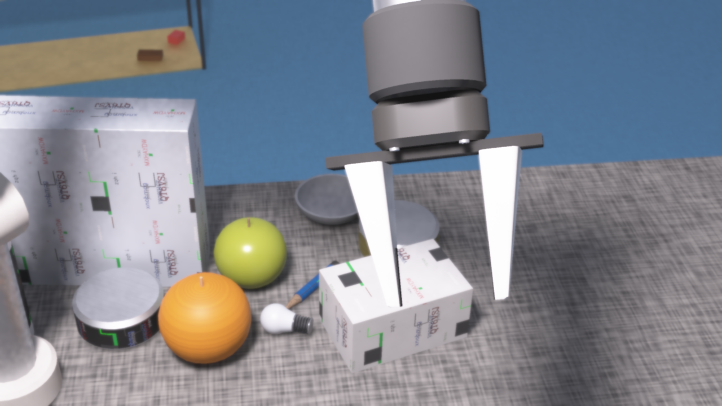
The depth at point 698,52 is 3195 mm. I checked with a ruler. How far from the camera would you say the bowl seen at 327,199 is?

1206 mm

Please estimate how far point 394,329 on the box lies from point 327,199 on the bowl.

289 mm

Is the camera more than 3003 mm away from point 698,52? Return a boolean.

true

